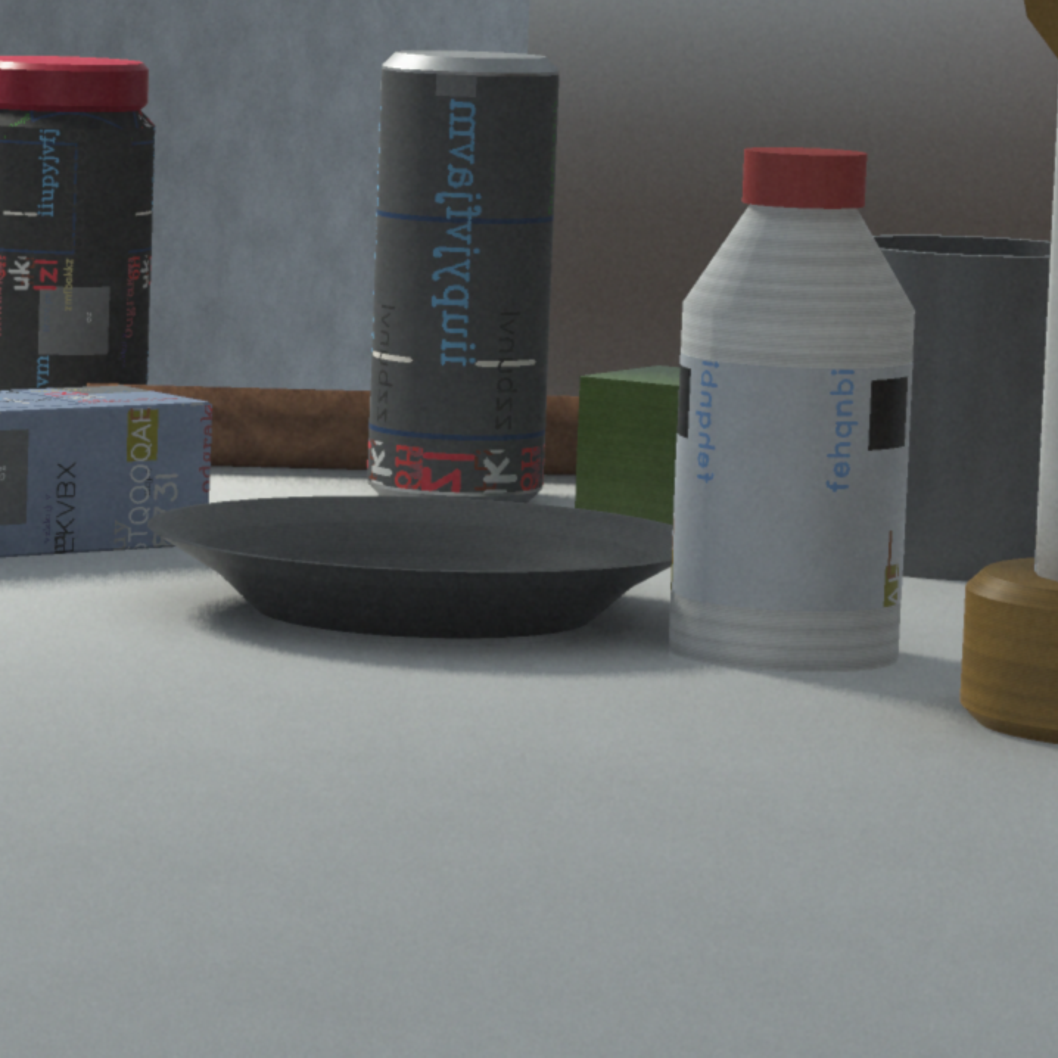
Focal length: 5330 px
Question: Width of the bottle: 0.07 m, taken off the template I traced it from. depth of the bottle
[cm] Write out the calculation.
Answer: True span = 7.0 cm (from the question)
Endpoints: (678, 404), (909, 414)
Apparent span = √((909 - 678)² + (414 - 404)²) = 231 px
Depth = focal length · true span / apparent span = 5330 · 7.0 / 231 = 161.5 cm
